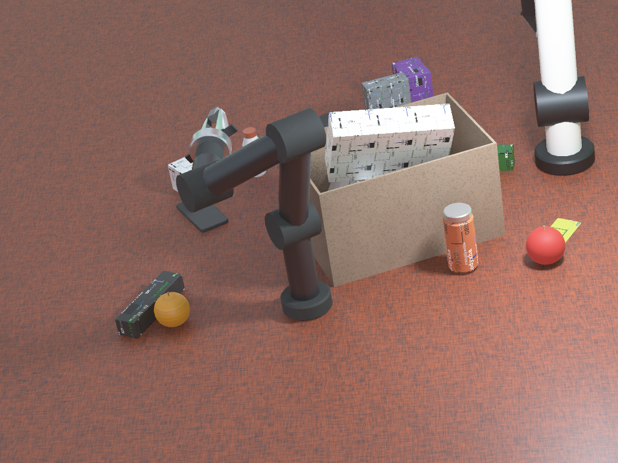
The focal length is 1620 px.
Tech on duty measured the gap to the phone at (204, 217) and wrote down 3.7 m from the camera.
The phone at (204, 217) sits 3.7 m from the camera.
